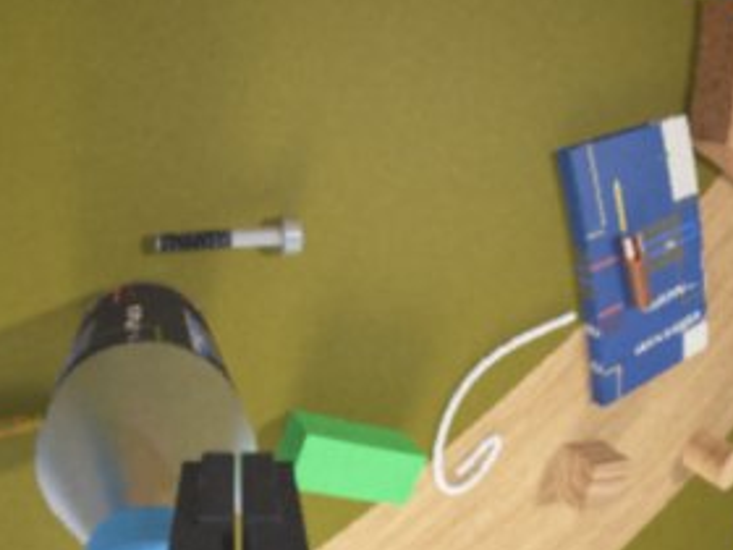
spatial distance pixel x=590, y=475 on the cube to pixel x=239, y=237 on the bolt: 10.7in
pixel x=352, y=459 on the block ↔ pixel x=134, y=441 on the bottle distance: 7.1in
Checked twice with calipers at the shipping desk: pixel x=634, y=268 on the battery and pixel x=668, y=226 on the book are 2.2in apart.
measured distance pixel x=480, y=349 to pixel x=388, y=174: 4.8in
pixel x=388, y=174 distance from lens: 12.5in
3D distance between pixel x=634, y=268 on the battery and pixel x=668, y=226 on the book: 2.2in
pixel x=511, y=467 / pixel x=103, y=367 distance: 12.4in
